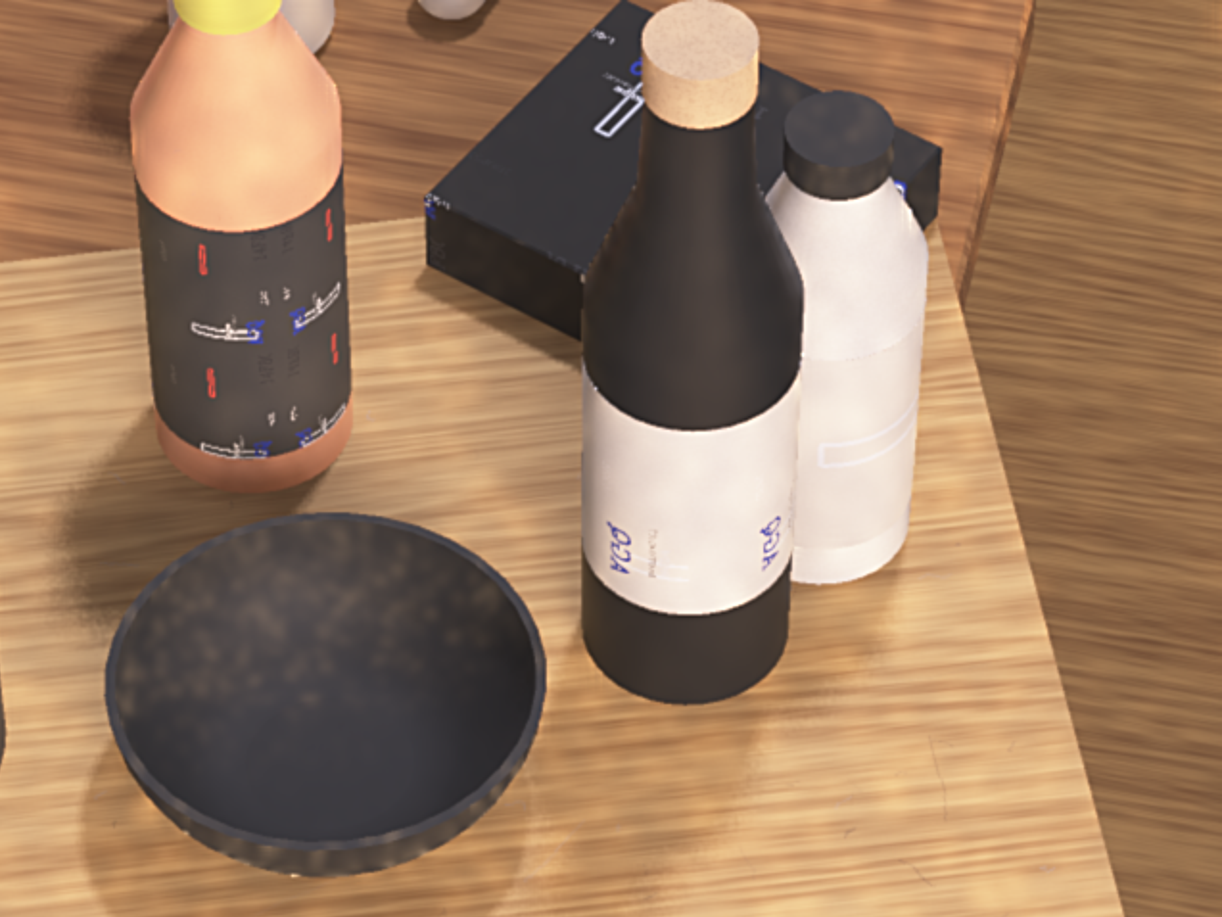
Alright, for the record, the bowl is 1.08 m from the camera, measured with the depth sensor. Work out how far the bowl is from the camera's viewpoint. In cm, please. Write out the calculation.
Depth = 108.0 cm (as stated)
No estimate is needed, so the answer is 108.0 cm.
